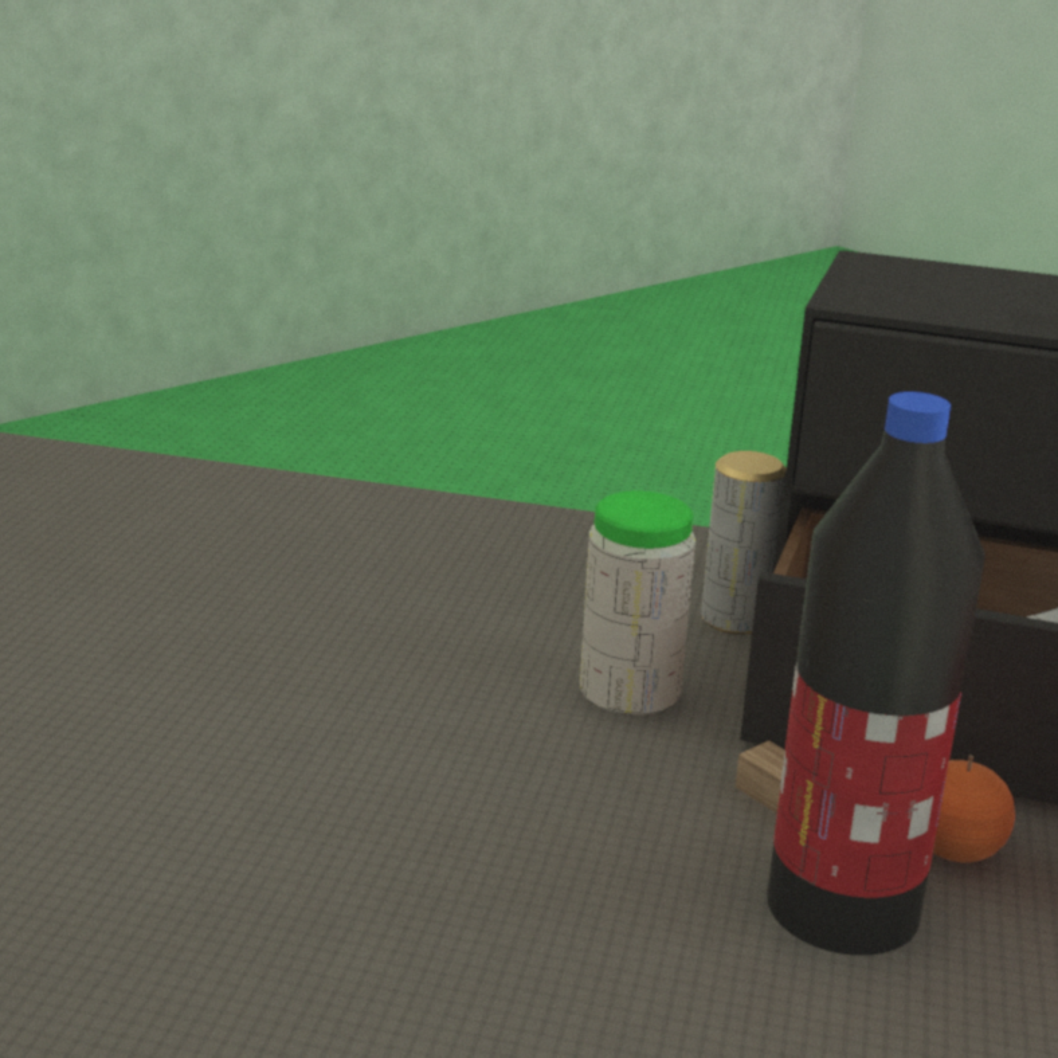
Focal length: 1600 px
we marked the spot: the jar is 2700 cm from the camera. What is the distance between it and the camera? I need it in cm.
About 107 cm, going by the photo. Is 2700 cm a typo?
